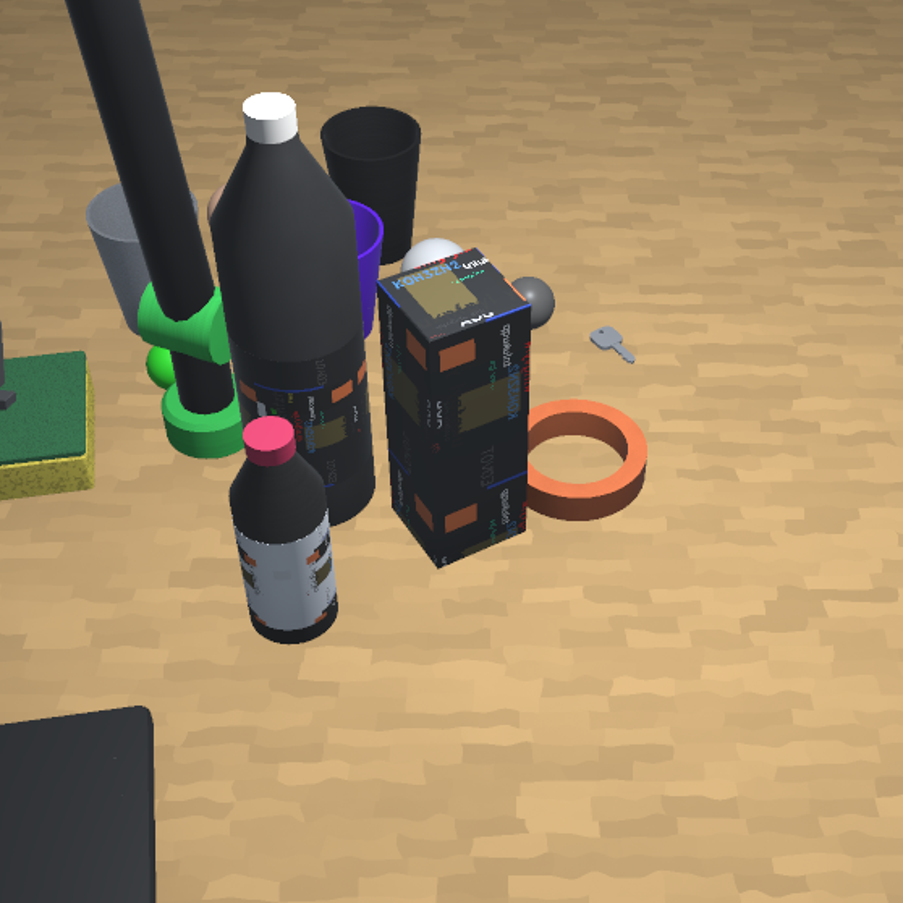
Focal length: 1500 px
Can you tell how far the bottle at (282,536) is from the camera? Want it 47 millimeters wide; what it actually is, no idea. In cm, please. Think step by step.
Physical size ≈ 5.7 cm
Endpoints: (235, 535), (328, 524)
Apparent size = √((328 − 235)² + (535 − 524)²) = 94 px
Depth = focal length × physical size / apparent size = 1500 × 5.7 / 94 = 91.0 cm
